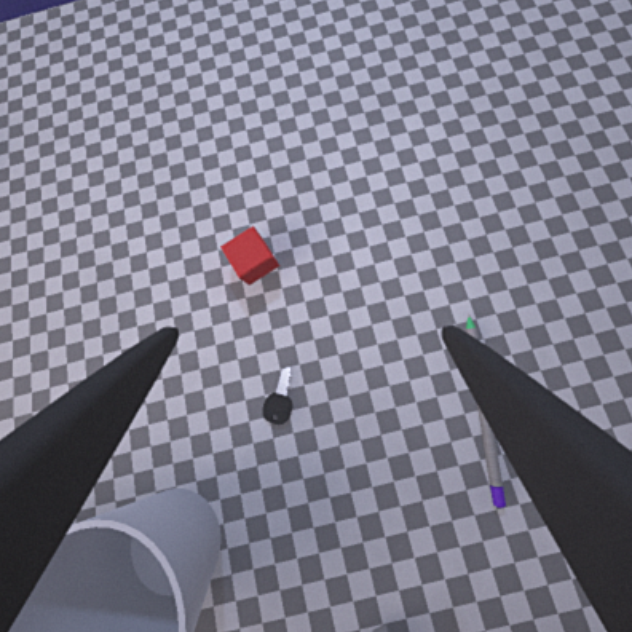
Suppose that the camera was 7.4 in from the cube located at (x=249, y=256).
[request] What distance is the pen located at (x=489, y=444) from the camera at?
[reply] The depth is 7.3 in.
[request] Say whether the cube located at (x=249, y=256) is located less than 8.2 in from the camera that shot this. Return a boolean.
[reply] true
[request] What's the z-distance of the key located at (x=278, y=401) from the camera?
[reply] 7.8 in.
